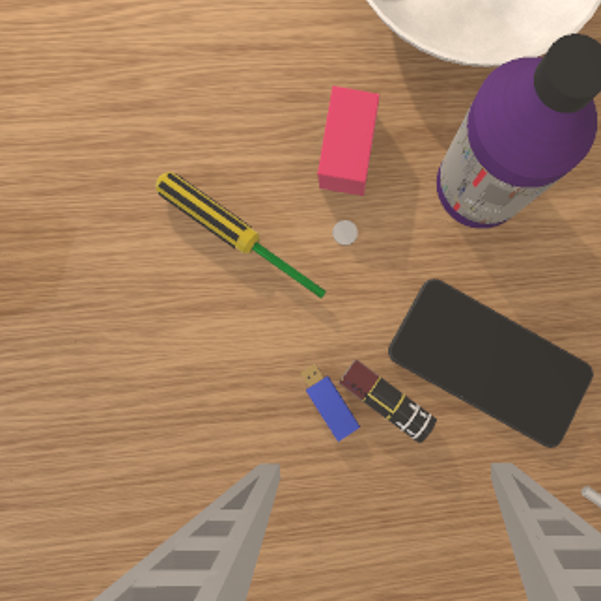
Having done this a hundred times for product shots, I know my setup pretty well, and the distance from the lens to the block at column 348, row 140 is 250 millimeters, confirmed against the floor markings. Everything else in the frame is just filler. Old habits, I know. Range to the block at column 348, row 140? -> The stated value is 250 millimeters.
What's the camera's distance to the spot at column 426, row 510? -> The camera is 247 millimeters from the spot at column 426, row 510.
